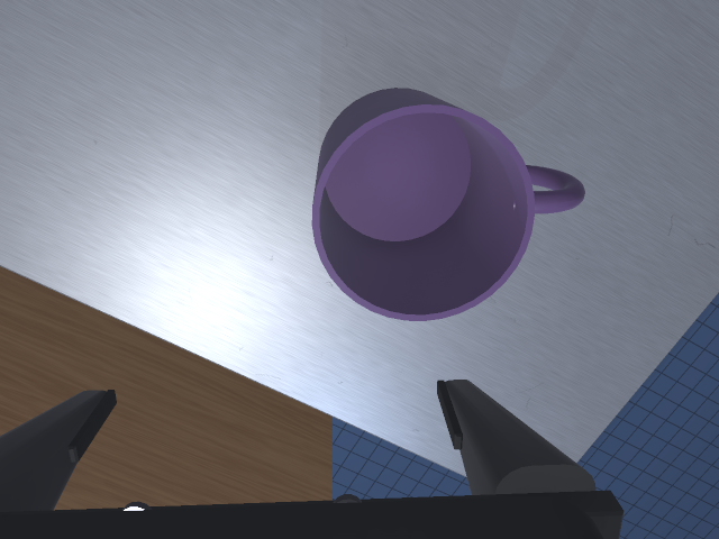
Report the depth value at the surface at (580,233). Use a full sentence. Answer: Relative to the camera, the surface at (580,233) sits at a depth of 35.1 centimeters.
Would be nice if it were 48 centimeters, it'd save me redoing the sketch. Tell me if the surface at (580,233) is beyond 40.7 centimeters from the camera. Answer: No.
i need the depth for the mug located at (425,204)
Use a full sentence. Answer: Relative to the camera, the mug located at (425,204) sits at a depth of 33.7 centimeters.
